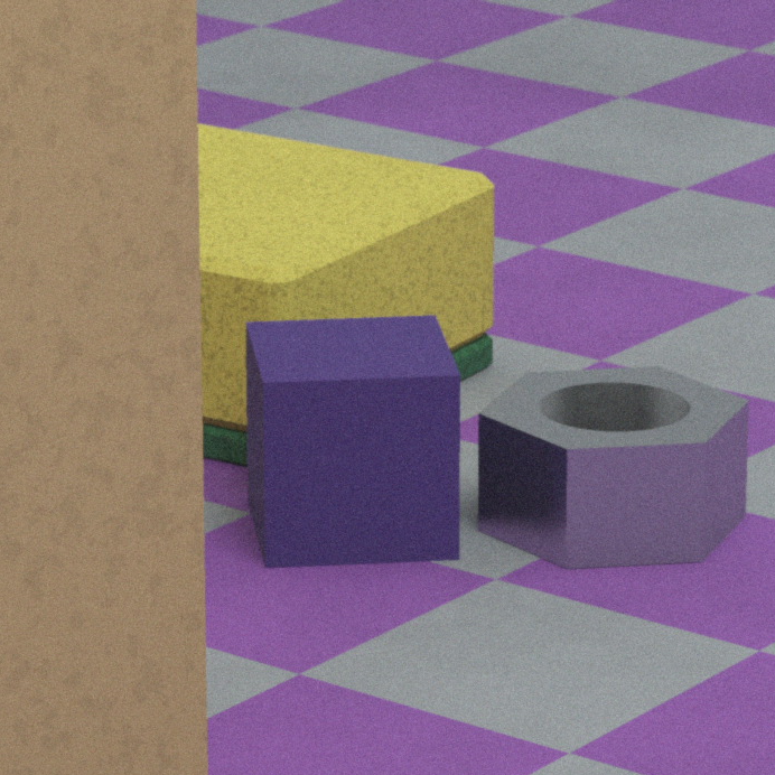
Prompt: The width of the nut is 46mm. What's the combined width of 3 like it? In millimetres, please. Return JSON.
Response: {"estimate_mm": 138}

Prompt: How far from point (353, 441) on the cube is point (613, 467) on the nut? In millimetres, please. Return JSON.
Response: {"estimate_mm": 43}

